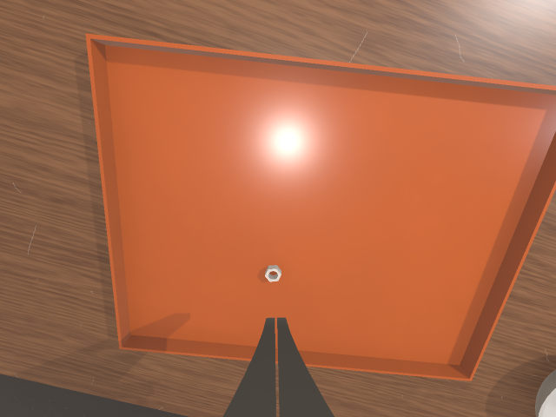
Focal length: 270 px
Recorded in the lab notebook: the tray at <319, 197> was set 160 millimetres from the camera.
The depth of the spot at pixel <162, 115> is 147 millimetres.
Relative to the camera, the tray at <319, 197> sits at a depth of 160 millimetres.
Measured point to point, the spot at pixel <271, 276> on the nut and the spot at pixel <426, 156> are 119 millimetres apart.
